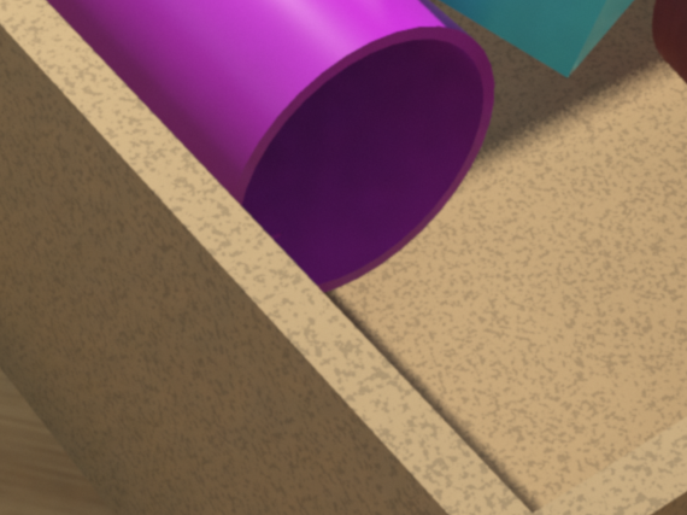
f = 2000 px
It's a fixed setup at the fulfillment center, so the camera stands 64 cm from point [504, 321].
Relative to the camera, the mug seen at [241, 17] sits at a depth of 53 cm.
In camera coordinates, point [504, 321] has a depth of 64 cm.
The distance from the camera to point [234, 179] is 53 cm.
